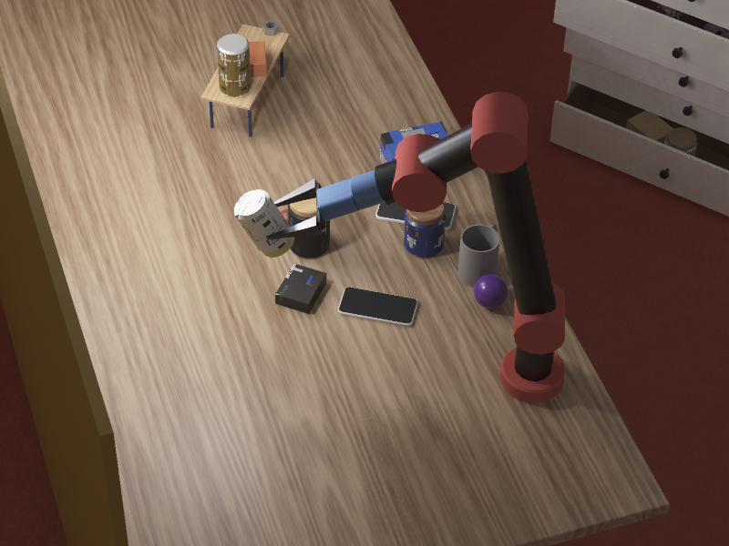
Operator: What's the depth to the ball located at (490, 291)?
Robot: about 3.52 m
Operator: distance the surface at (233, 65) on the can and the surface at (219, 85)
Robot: about 0.09 m
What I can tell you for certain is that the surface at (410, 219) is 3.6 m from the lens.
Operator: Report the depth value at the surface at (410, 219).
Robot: 3.6 m
